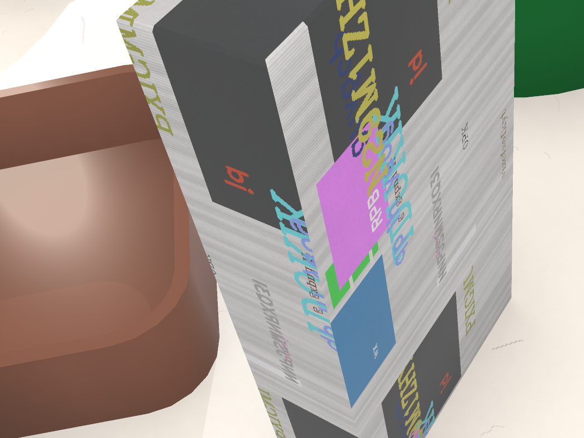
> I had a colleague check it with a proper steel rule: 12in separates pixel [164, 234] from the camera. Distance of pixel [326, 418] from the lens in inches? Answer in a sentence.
The depth is 7.9in.
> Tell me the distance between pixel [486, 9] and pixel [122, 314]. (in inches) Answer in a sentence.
It comes to 6.3in.
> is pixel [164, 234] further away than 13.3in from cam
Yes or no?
no
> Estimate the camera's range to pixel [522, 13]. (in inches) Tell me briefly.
11.6in from the camera.
